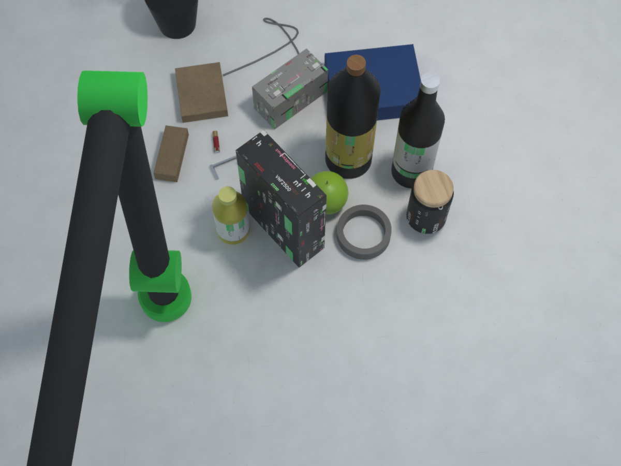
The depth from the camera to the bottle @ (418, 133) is 63.3 inches.
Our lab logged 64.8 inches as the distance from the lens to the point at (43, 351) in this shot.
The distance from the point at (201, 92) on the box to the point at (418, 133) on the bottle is 18.2 inches.
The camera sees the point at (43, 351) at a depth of 64.8 inches.
